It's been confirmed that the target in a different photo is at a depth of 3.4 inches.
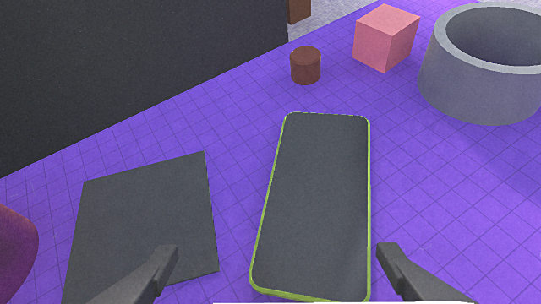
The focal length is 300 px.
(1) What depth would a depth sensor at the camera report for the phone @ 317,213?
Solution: Approx. 7.5 inches
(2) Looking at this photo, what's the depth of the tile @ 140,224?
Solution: Approx. 8.2 inches
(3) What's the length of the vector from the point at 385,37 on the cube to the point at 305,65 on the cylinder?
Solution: Approx. 2.8 inches
